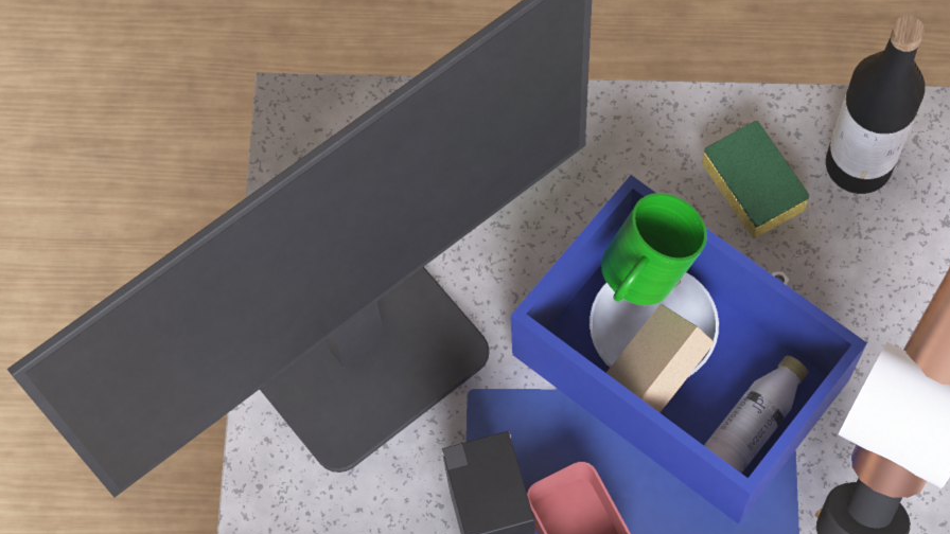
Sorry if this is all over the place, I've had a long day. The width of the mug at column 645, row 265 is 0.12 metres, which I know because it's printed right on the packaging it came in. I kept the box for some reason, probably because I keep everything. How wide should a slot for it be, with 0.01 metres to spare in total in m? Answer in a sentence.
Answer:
It works out to 0.13 metres.
